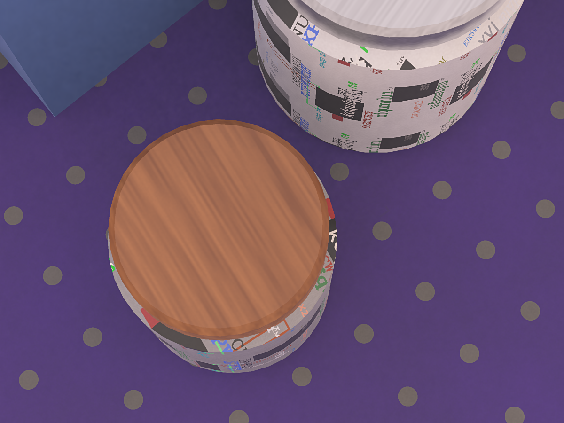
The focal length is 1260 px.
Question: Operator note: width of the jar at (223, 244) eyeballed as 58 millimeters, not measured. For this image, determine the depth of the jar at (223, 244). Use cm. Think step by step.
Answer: Actual size ≈ 6.8 cm
Endpoints: (143, 322), (309, 164)
Size in pixels = √((309 - 143)² + (322 - 164)²) = 229 px
Depth = focal length × actual size / size in pixels = 1260 × 6.8 / 229 = 37.4 cm
